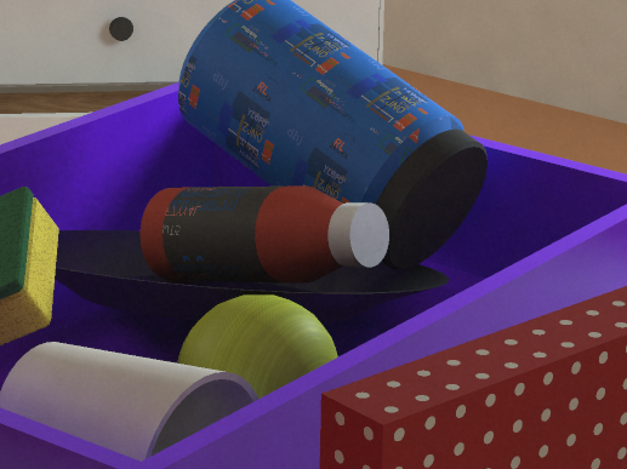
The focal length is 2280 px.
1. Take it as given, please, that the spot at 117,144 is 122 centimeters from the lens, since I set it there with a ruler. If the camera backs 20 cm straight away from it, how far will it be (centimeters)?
142
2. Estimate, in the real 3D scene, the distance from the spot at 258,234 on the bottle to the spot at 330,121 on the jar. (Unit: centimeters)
7.3
